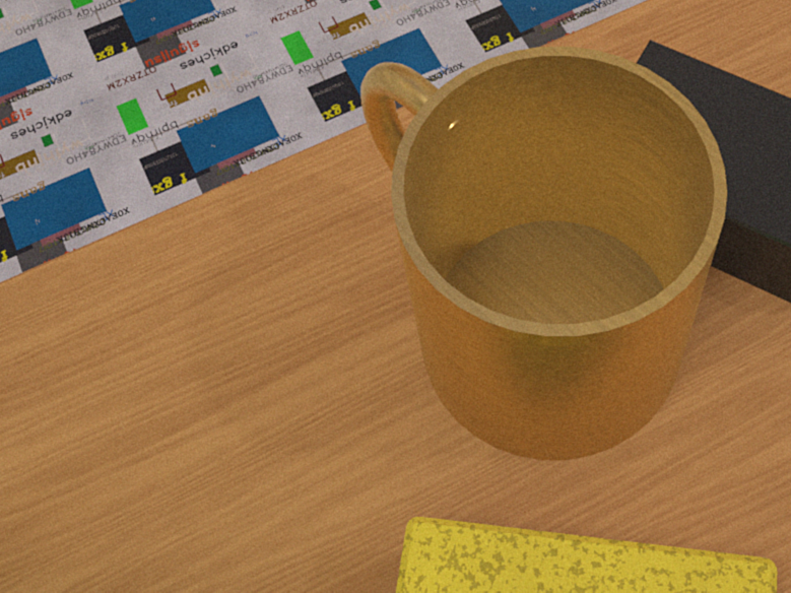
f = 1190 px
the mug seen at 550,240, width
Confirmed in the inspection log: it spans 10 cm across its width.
10 cm

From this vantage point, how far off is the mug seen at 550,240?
48.4 cm

